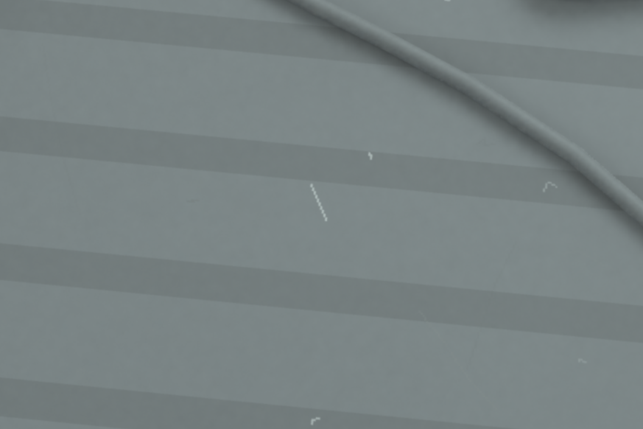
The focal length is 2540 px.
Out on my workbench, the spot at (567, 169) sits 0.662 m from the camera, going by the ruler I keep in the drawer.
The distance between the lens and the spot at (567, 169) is 0.662 m.
